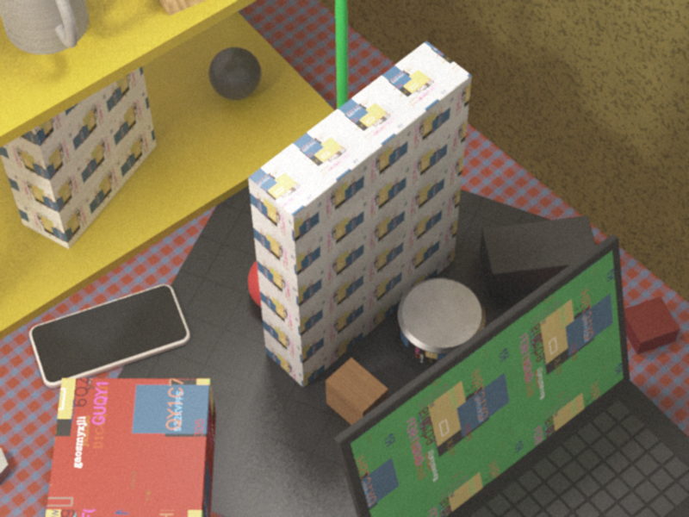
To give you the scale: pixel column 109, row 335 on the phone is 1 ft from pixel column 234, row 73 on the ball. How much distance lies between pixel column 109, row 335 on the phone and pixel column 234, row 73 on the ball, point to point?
1 ft.
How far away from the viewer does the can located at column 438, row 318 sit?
~4.8 ft.
